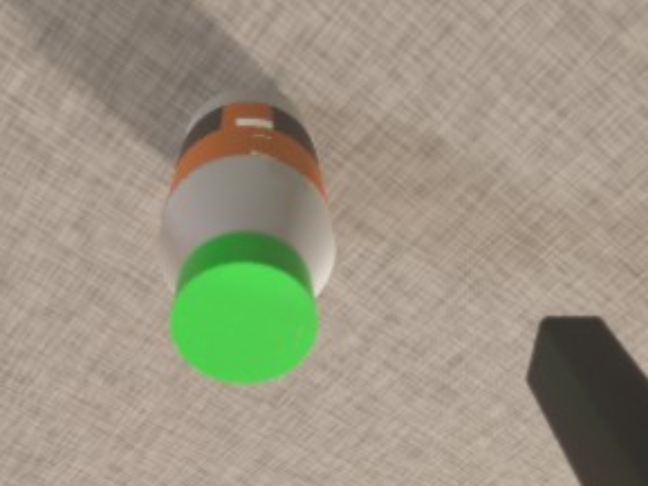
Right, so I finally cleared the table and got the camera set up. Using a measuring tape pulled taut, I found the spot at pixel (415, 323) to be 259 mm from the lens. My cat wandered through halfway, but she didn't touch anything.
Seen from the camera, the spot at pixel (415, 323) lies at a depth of 259 mm.
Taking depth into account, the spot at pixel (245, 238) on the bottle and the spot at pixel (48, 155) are 111 mm apart.
